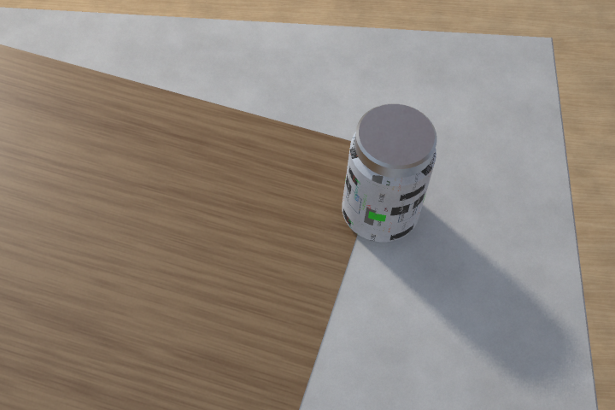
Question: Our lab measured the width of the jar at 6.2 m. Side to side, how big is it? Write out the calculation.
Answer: 6.2 m can't be right, so I'll go by the picture.
Distance from the camera ≈ 66.0 cm
Edges: (347, 166), (429, 179)
Size in the image = √((429 - 347)² + (179 - 166)²) = 83 px
Focal length ≈ 880 px
Actual size = distance from the camera · size in the image / focal length = 66.0 · 83 / 880 = 6.2 cm
